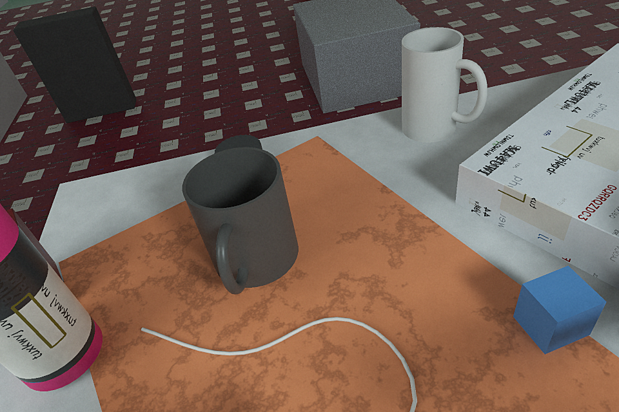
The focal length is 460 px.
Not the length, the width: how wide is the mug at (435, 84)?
0.092 m
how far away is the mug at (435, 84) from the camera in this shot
0.505 m
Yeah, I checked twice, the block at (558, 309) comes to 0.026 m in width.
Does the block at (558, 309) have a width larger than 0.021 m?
Yes
